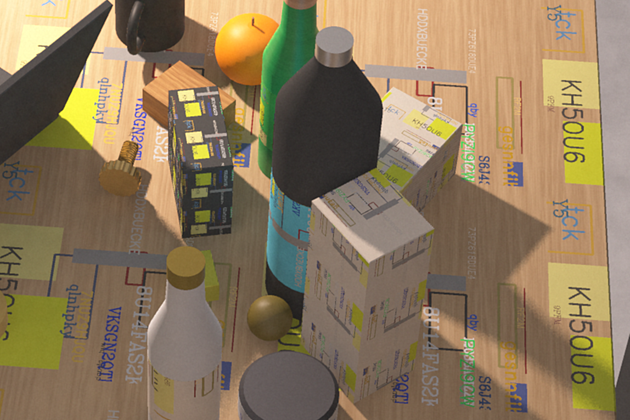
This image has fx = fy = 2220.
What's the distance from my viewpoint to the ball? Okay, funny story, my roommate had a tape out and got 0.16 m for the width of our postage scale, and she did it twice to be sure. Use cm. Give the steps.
Physical size ≈ 3.9 cm
Edges: (253, 302), (285, 333)
Apparent size = sqrt((285 - 253)^2 + (333 - 302)^2) = 45 px
Depth = focal length * physical size / apparent size = 2220 * 3.9 / 45 = 192.4 cm
